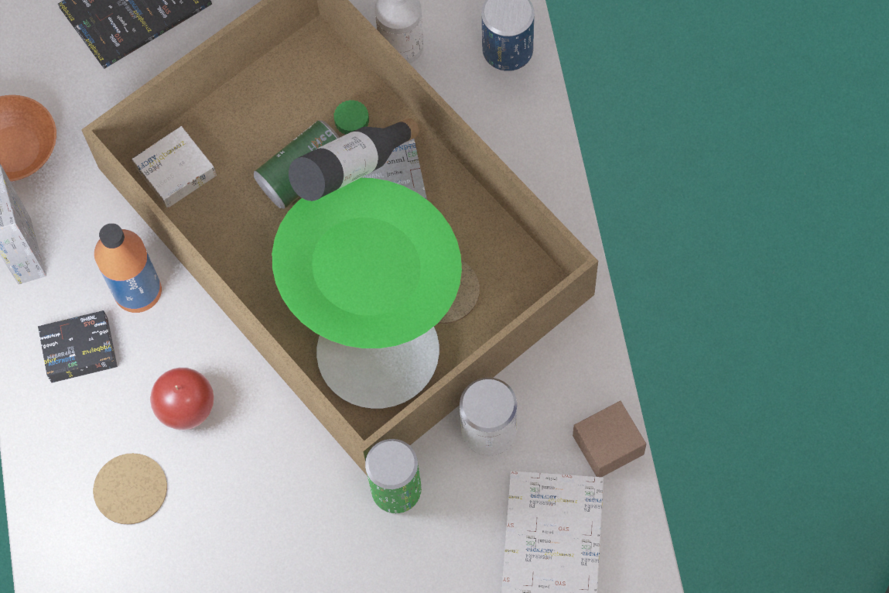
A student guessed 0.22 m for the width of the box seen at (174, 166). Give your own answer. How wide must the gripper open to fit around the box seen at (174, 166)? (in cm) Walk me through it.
Depth ≈ 265.4 cm
Edge pixels: (149, 183), (199, 149)
Size in pixels = sqrt((199 - 149)^2 + (183 - 149)^2) = 60 px
Focal length ≈ 1910 px
Actual size = depth * size in pixels / focal length = 265.4 * 60 / 1910 = 8.3 cm
